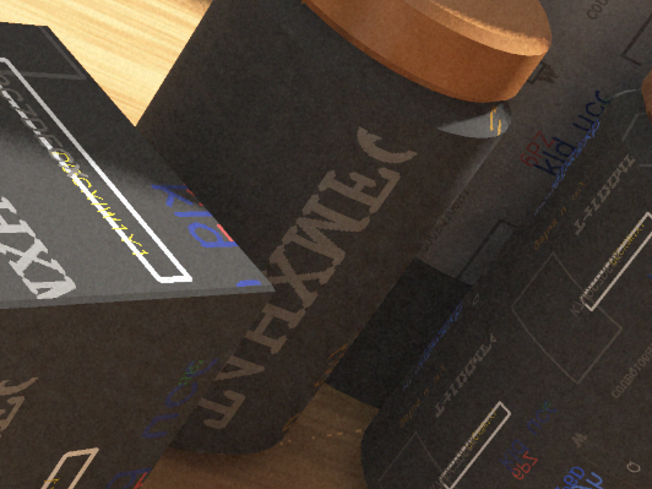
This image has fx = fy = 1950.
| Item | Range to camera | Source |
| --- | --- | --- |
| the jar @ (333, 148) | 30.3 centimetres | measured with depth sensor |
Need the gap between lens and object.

The stated value is 30.3 centimetres.

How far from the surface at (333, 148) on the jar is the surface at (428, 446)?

Straight line: 6.6 centimetres.

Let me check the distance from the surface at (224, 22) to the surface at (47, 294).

Straight line: 8.3 centimetres.

